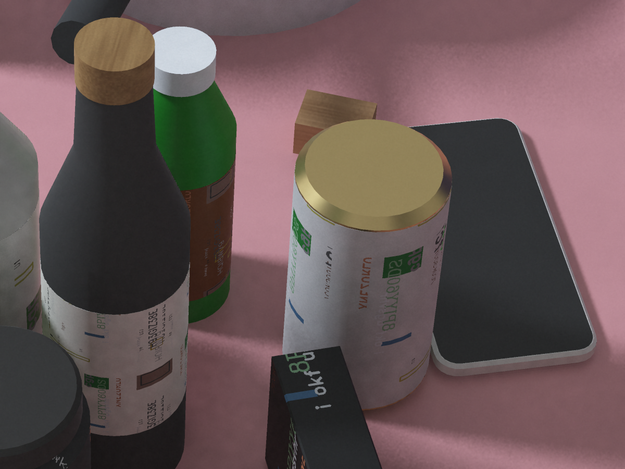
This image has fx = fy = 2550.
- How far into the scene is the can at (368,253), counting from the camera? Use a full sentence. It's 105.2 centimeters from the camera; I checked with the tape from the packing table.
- The range from the camera to the can at (368,253) is 105.2 centimeters.
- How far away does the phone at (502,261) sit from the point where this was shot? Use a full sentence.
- The depth of the phone at (502,261) is 118.6 centimeters.
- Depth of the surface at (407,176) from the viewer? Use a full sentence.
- The depth of the surface at (407,176) is 105.9 centimeters.
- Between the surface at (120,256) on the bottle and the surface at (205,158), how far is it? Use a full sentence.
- The direct distance between the surface at (120,256) on the bottle and the surface at (205,158) works out to 11.4 centimeters.
